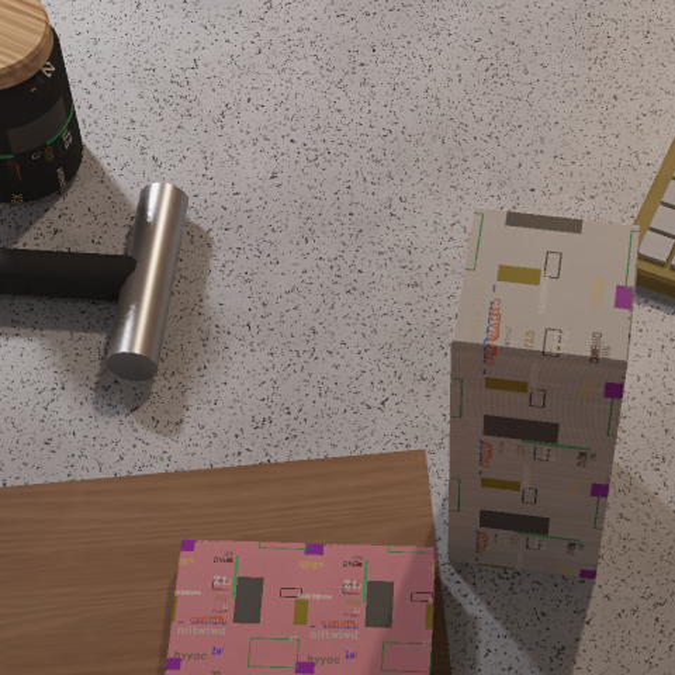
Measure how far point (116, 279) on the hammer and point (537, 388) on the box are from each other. Straight line: 11.7 inches.
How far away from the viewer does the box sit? 32.2 inches.
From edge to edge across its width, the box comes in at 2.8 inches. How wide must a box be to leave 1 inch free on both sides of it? It works out to 4.8 inches.
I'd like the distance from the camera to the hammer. 40.1 inches.
